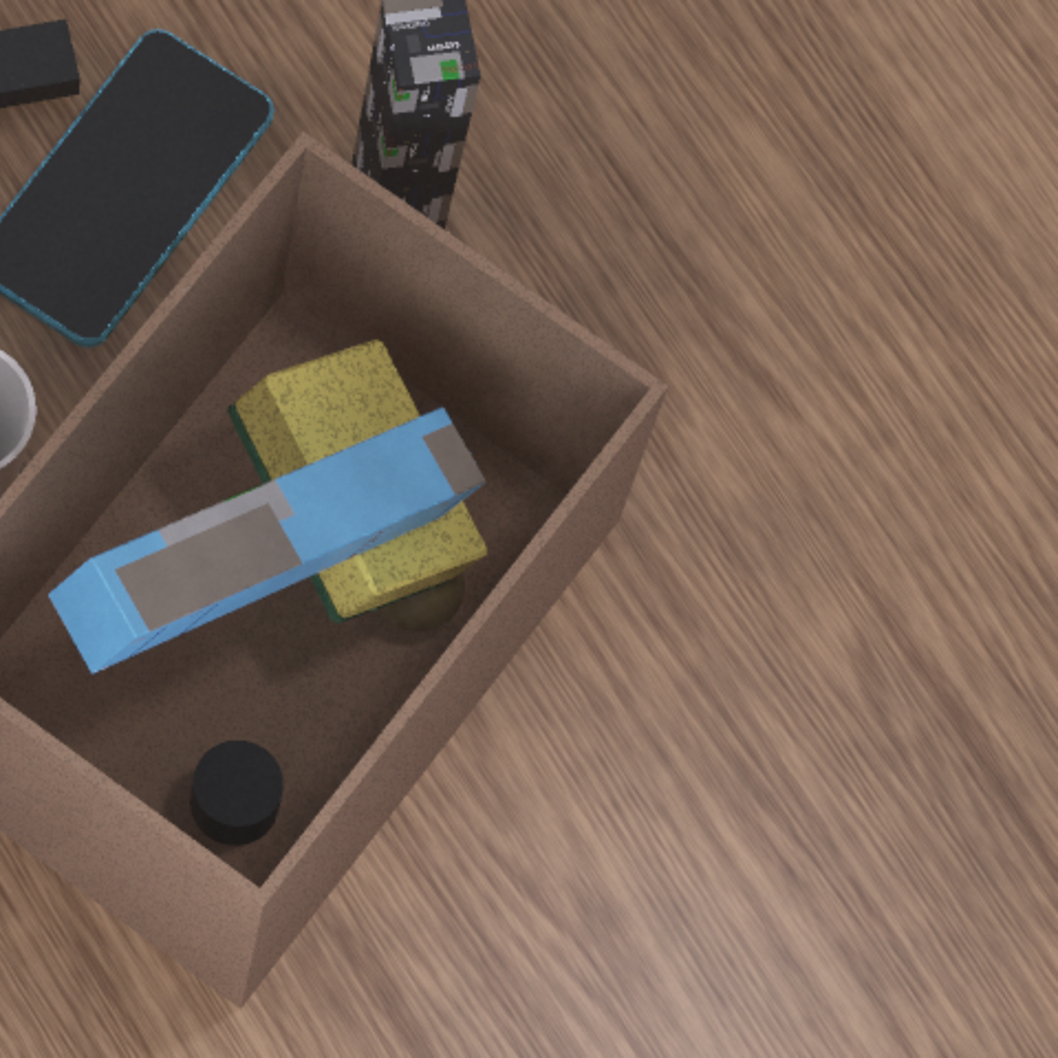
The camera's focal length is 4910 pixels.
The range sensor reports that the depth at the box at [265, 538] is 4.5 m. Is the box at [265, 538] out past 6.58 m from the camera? No.
